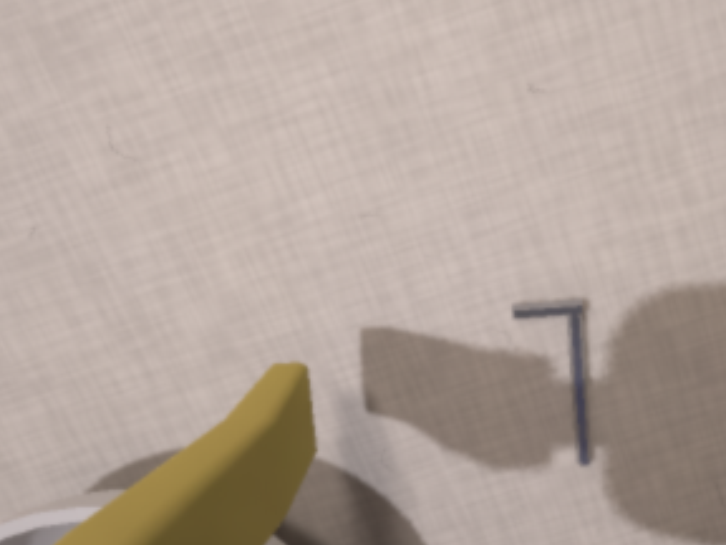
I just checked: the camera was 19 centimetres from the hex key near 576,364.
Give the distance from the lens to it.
19 centimetres

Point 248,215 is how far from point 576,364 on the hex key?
8.8 centimetres

